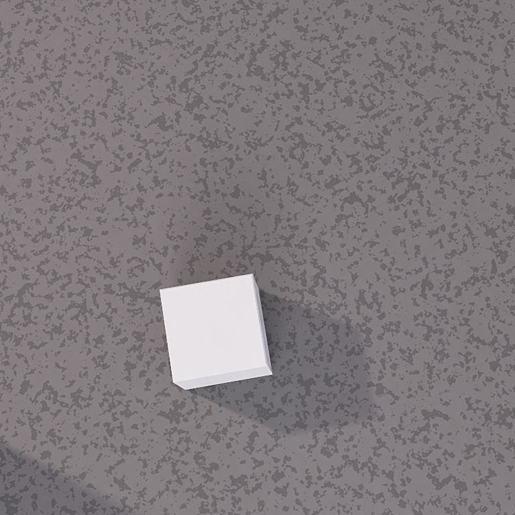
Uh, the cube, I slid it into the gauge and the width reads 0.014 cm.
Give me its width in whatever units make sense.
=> That 0.014 cm doesn't fit this picture. I'd estimate 2.8 cm.
